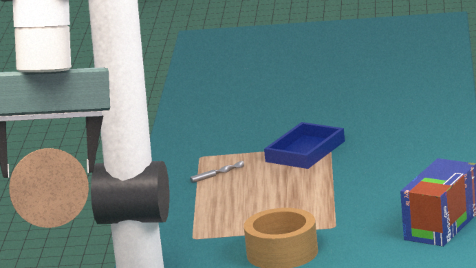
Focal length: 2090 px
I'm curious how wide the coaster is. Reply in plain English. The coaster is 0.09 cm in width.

0.09 cm can't be right. It looks like about 0.09 metres.

